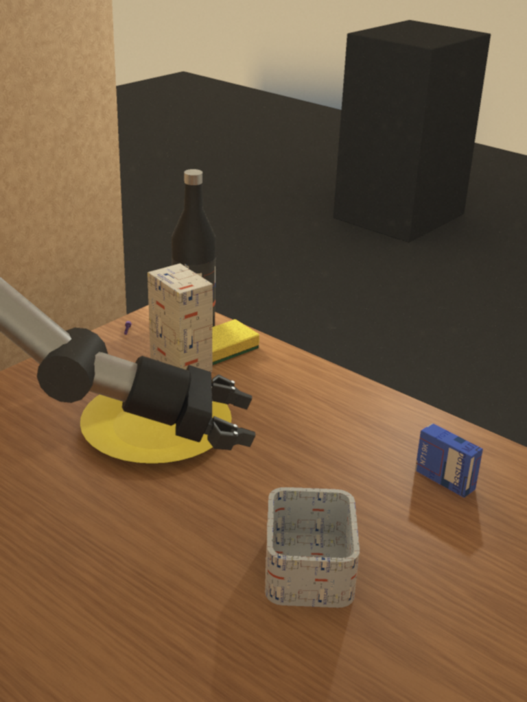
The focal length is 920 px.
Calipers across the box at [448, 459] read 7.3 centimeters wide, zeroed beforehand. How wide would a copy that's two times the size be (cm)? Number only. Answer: 14.6
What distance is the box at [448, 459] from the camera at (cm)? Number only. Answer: 101.9
